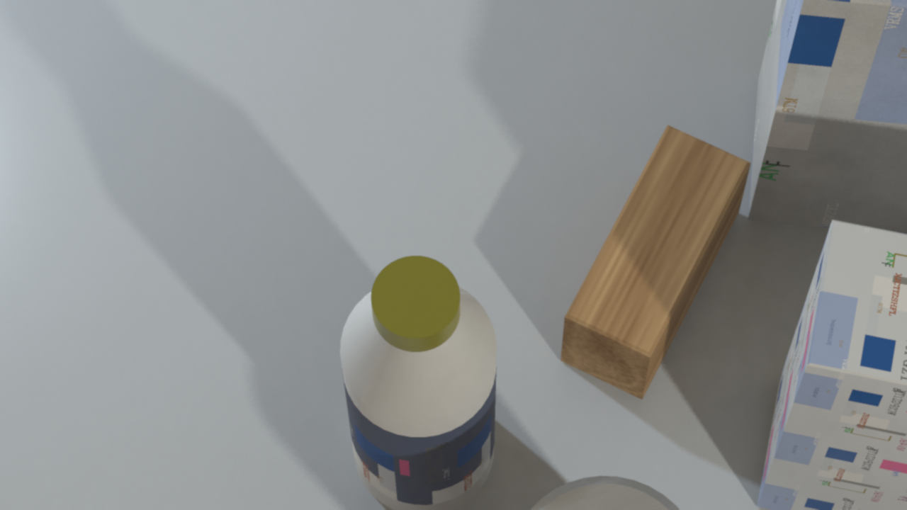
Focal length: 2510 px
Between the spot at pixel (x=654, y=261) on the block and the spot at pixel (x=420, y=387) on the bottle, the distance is 141 mm.
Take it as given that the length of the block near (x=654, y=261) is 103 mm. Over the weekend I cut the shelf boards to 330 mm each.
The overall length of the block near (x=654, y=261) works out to 103 mm.
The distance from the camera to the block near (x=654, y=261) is 971 mm.
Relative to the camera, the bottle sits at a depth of 870 mm.
